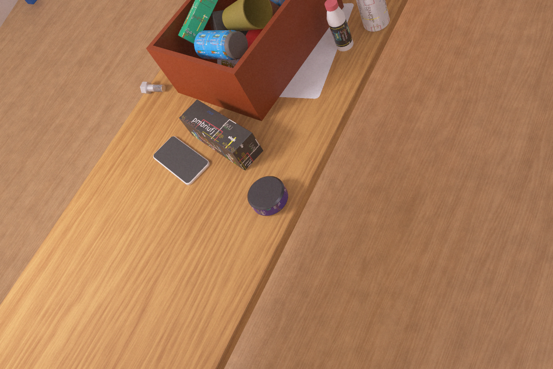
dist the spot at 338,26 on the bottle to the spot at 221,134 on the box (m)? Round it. ~0.4 m
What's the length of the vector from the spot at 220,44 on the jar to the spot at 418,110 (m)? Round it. ~1.2 m
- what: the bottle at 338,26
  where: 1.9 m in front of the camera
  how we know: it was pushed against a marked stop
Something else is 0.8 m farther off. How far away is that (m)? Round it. 2.7 m
